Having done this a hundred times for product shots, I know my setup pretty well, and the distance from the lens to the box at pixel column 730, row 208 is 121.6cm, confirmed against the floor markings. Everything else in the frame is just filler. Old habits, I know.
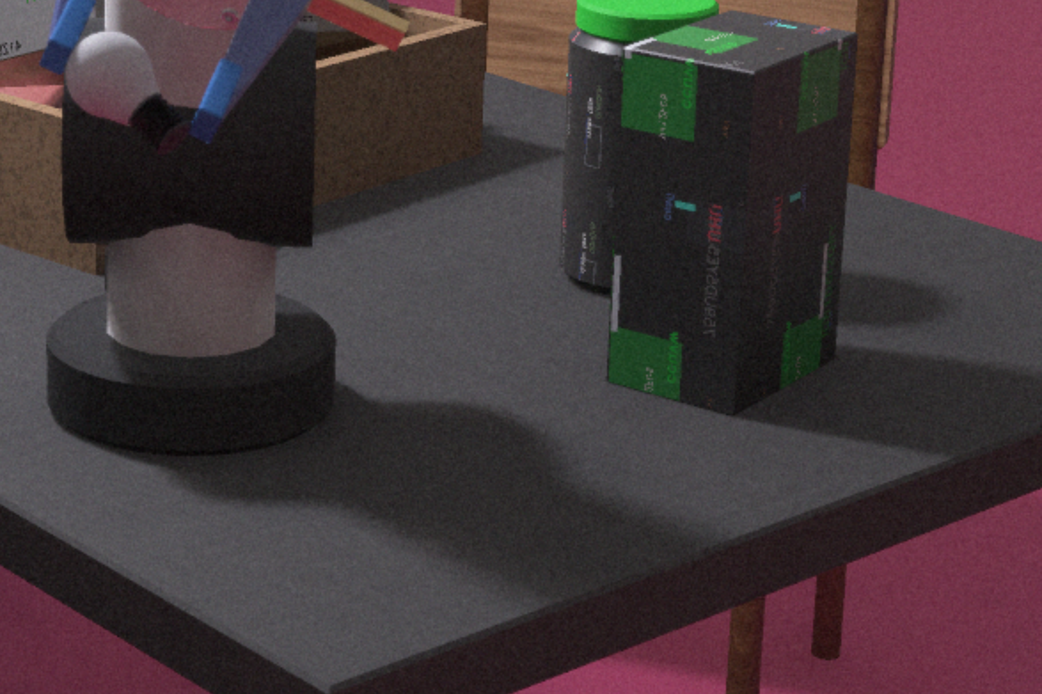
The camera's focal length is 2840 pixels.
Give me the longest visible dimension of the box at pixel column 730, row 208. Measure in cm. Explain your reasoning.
Distance = 121.6 cm, as given
Edge pixels: (714, 411), (742, 13)
Span in pixels = sqrt((742 - 714)^2 + (411 - 13)^2) = 399 px
True span = distance * span in pixels / focal length = 121.6 * 399 / 2840 = 17.1 cm
